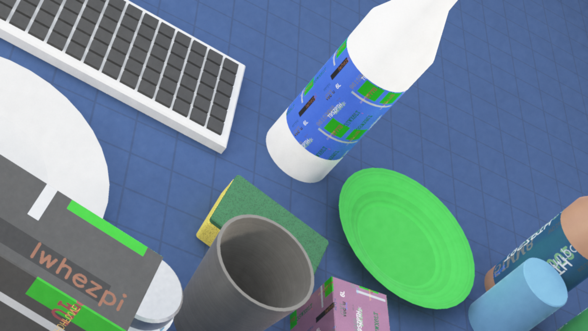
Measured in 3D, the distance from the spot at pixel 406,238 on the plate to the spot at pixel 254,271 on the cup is 10 inches.
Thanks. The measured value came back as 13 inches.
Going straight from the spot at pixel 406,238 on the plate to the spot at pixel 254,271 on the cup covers 13 inches.
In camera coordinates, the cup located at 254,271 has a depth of 45 inches.
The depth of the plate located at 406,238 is 56 inches.
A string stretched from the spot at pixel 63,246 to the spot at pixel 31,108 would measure 18 inches.
